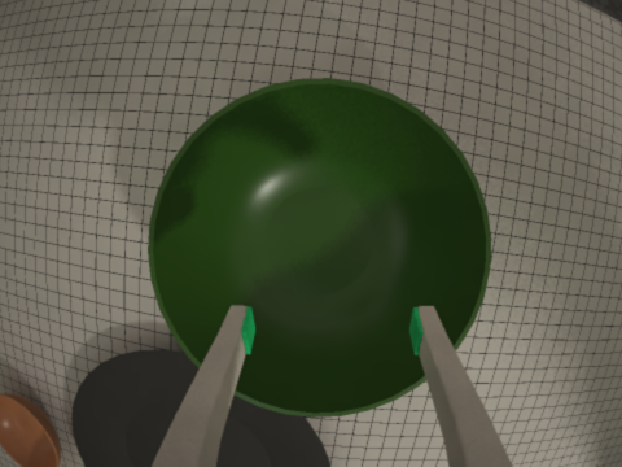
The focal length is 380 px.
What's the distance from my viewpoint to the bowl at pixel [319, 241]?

approx. 24.3 centimetres

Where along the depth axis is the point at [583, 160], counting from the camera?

approx. 23.5 centimetres

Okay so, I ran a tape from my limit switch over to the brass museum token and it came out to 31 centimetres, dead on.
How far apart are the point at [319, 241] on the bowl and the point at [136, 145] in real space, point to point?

approx. 14.4 centimetres

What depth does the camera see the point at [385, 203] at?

approx. 23.5 centimetres

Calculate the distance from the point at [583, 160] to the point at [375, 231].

approx. 17.8 centimetres

